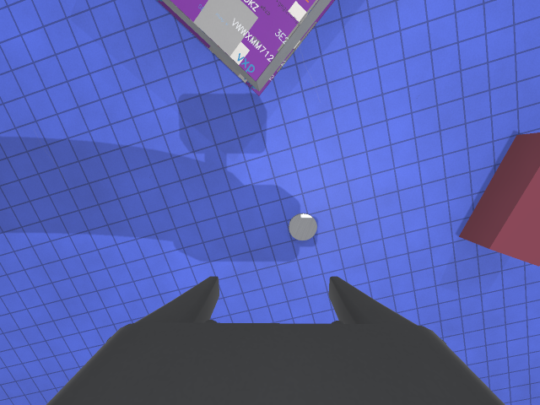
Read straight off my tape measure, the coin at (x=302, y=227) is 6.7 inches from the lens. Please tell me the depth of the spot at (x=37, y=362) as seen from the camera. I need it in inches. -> 8.2
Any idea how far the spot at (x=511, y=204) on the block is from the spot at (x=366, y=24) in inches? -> 6.5
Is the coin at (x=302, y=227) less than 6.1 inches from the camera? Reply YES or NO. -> NO
